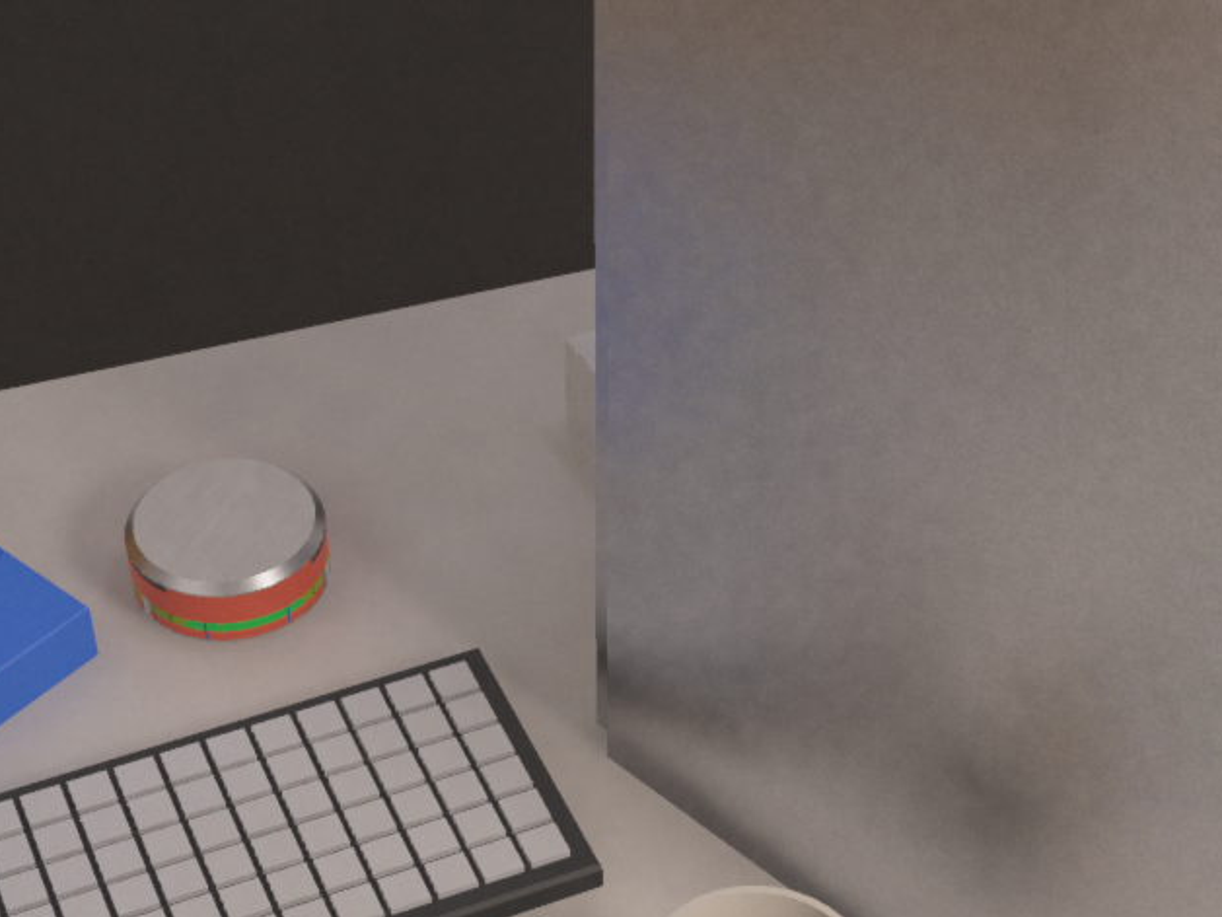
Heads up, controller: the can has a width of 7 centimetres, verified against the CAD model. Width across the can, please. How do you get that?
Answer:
Real size ≈ 7.0 cm (as stated)
Answer: 7.0 cm
